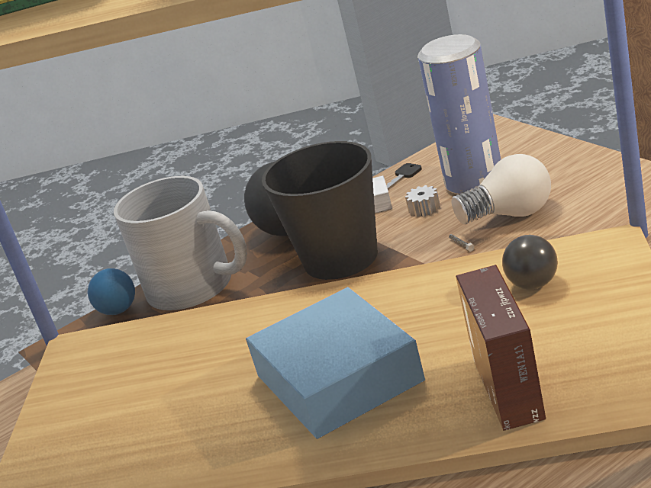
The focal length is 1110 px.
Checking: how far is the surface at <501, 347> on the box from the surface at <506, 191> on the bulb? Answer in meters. 0.267 meters
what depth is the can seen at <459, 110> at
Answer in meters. 0.93 meters
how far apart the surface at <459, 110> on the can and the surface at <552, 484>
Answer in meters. 0.376 meters
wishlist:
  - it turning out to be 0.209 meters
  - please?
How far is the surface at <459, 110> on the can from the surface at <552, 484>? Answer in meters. 0.376 meters
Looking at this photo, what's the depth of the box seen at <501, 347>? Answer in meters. 0.654 meters
